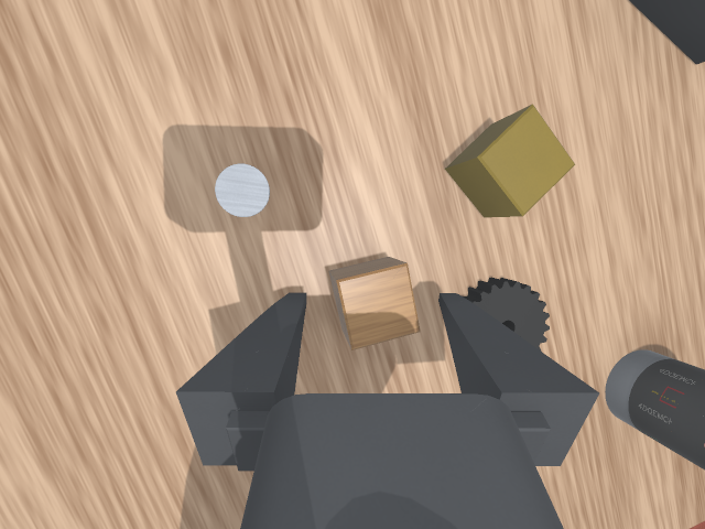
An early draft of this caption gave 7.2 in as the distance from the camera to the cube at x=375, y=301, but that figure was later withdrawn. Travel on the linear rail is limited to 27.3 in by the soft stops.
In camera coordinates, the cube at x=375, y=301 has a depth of 5.8 in.
